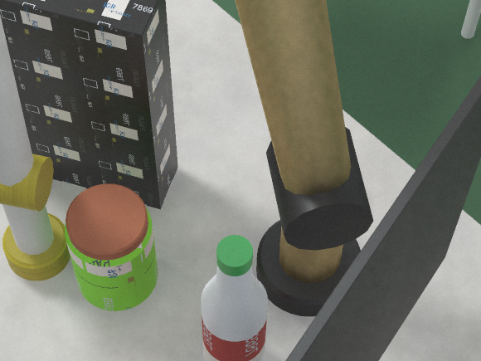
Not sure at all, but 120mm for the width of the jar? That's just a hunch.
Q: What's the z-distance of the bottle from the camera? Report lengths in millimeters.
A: approximately 981mm
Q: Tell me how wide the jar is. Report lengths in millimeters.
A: approximately 82mm
